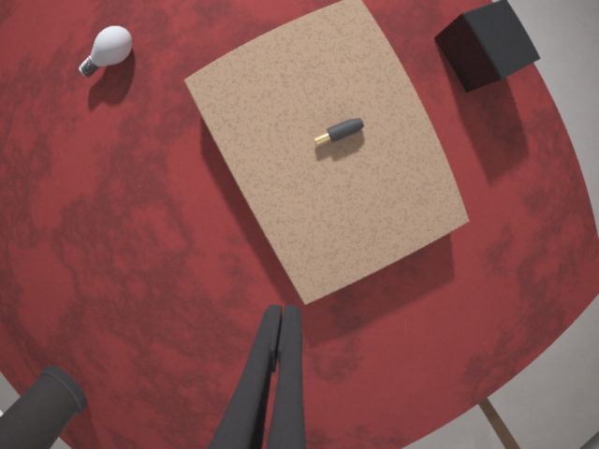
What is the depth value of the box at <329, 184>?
Maybe 20 centimetres.
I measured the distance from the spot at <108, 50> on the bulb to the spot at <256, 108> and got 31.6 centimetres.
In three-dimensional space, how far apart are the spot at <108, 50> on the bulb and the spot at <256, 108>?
31.6 centimetres, going by the figure you gave.
